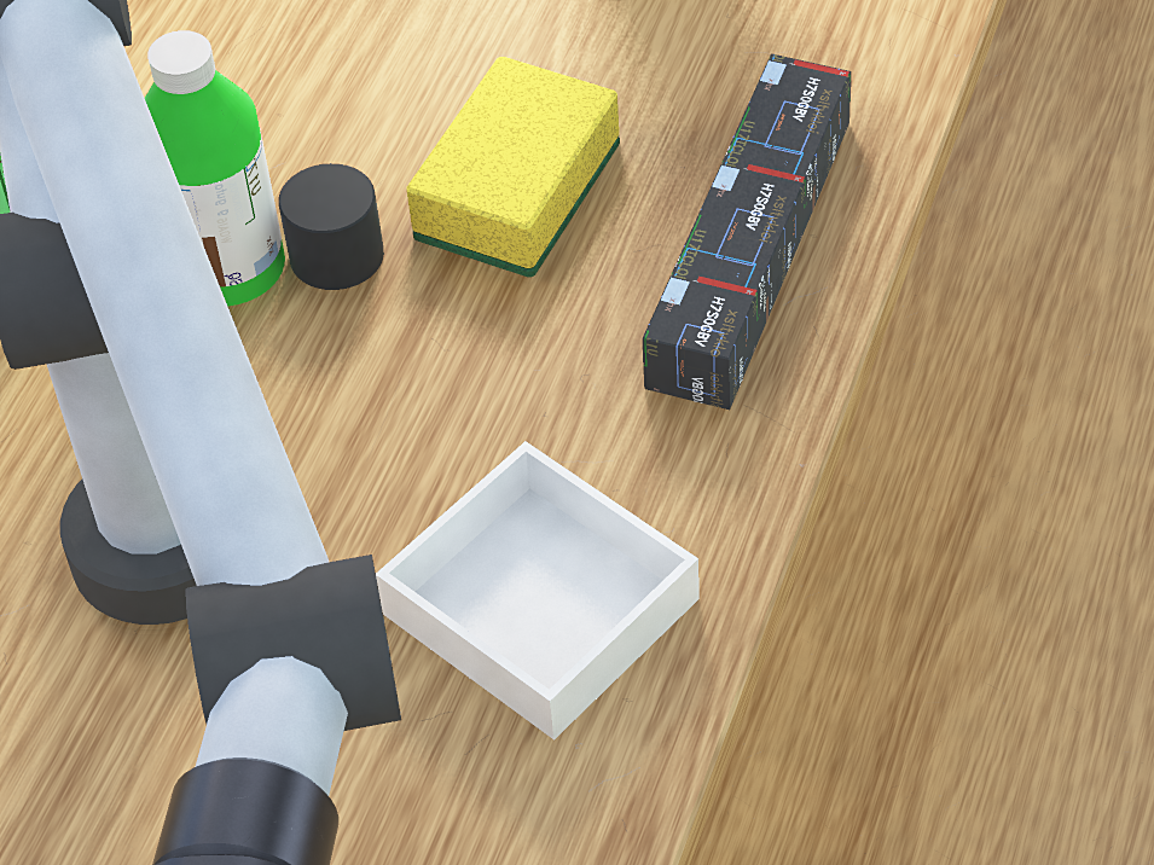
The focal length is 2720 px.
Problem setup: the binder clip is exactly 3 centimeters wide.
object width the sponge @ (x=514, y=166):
8 centimeters
